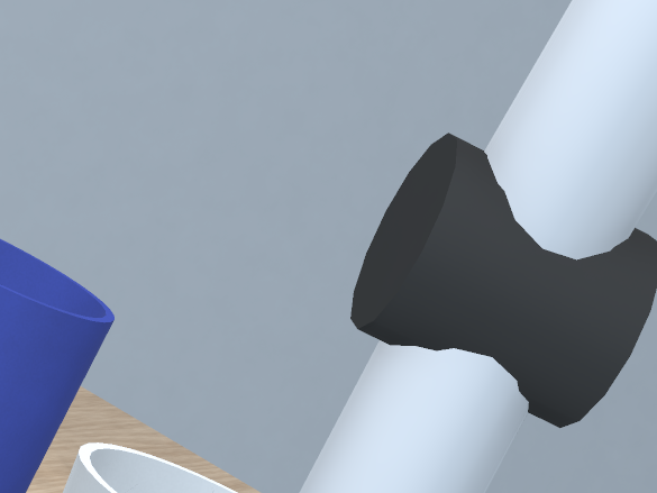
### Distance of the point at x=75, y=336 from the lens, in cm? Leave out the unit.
83.6

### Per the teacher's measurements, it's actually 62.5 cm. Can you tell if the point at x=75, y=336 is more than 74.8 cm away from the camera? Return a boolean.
False

